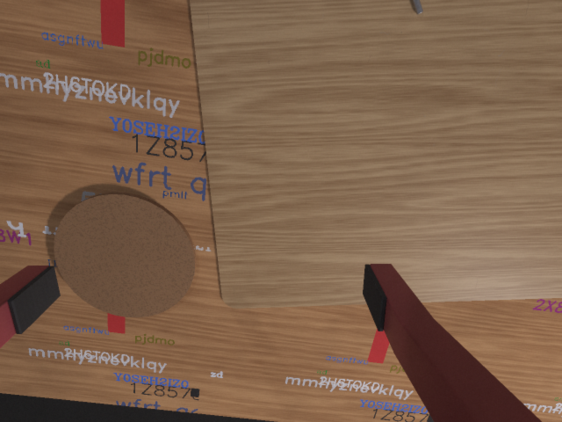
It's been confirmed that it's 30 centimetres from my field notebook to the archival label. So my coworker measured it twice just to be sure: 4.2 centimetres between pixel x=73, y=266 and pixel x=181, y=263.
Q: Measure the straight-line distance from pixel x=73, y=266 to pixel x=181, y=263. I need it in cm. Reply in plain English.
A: It comes to 4.2 centimetres.
